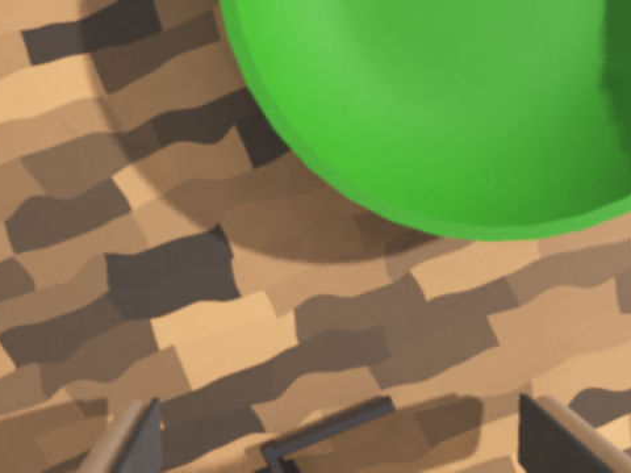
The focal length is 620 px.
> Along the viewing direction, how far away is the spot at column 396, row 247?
15.1 cm.
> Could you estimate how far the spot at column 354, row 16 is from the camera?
Somewhere near 13.8 cm.
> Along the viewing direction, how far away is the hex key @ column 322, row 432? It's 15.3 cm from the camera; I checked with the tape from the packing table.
The stated value is 15.3 cm.
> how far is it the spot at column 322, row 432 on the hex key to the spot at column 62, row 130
It comes to 9.6 cm.
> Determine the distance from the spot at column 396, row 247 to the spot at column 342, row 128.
It comes to 3.4 cm.
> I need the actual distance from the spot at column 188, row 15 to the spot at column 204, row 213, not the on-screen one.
Straight line: 4.6 cm.
